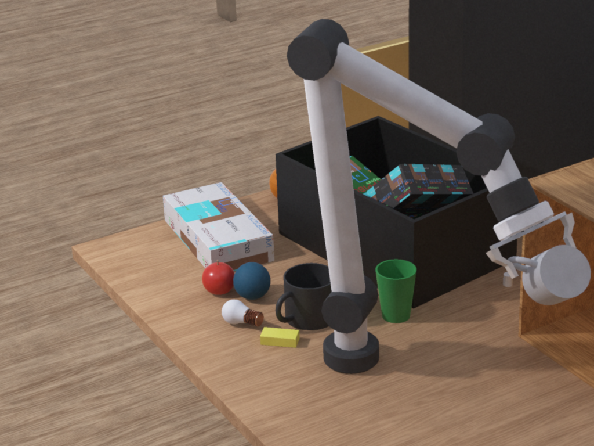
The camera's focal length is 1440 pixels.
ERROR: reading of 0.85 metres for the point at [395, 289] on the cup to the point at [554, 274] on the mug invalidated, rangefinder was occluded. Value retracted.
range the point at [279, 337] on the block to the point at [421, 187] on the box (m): 0.37
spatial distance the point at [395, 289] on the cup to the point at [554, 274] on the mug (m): 0.38
